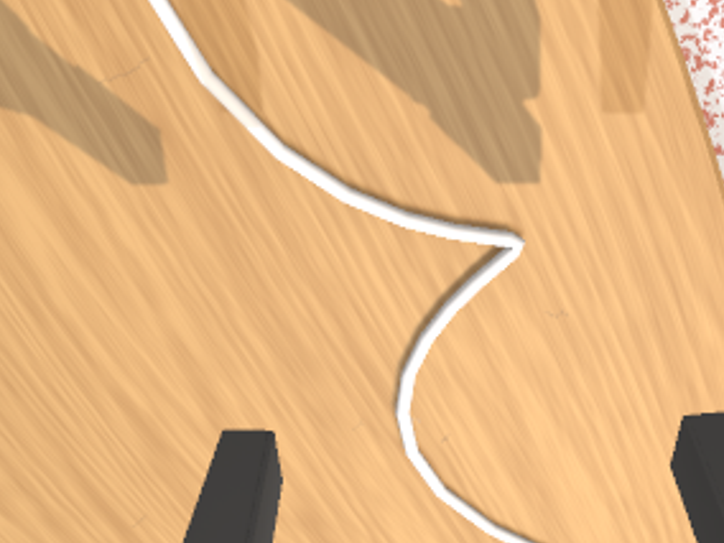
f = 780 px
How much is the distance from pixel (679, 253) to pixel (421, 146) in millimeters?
64 millimetres

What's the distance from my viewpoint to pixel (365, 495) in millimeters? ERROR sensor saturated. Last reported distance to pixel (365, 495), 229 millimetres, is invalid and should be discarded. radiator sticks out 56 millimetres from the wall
211 millimetres

